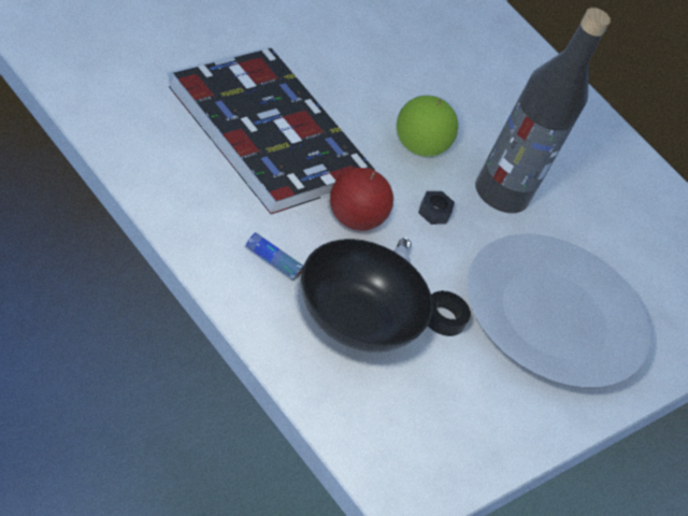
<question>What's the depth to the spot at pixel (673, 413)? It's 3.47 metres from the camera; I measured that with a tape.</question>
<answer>3.47 metres.</answer>
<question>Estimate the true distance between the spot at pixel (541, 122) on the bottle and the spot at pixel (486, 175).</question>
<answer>0.13 metres</answer>
